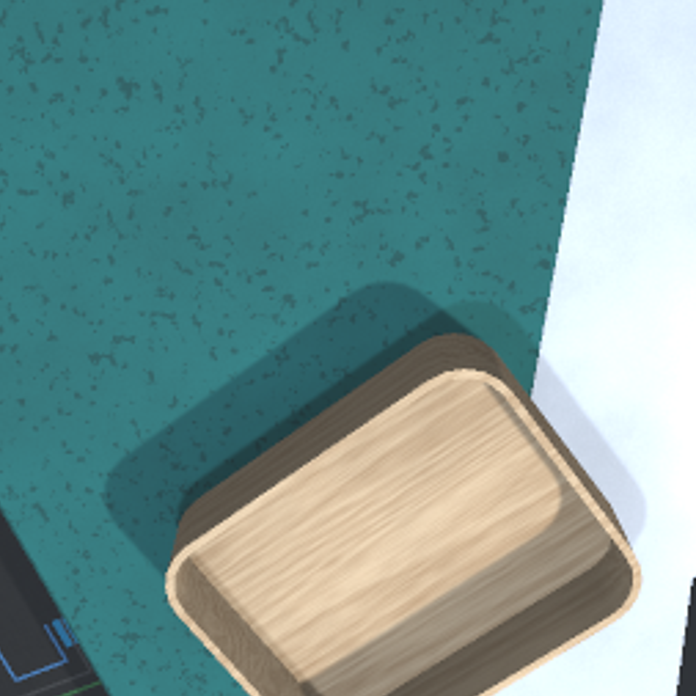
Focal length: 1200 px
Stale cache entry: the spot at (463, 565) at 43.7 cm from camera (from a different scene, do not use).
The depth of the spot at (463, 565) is 39 cm.
